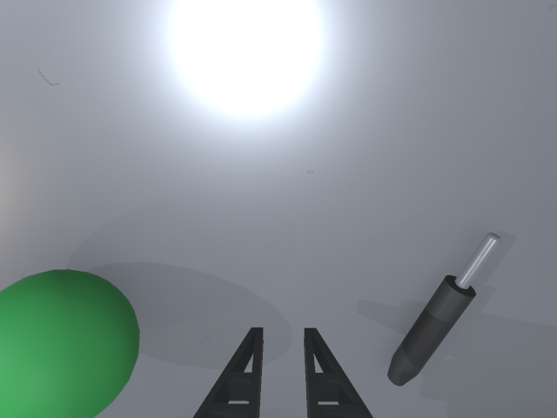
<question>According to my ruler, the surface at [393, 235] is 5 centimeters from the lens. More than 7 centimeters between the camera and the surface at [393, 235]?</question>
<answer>No</answer>
